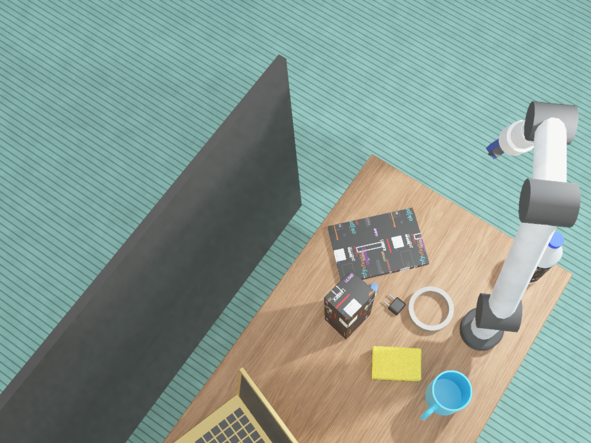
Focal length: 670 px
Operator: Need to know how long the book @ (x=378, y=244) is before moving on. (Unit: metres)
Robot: 0.2 m
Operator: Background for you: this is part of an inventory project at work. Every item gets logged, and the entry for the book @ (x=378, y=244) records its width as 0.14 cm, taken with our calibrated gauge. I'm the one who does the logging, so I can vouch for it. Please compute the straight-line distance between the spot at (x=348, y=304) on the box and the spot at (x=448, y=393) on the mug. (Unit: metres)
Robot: 0.31 m
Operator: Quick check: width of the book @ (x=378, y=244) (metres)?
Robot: Roughly 0.14 m. The 0.14 cm figure must have the wrong number or unit.
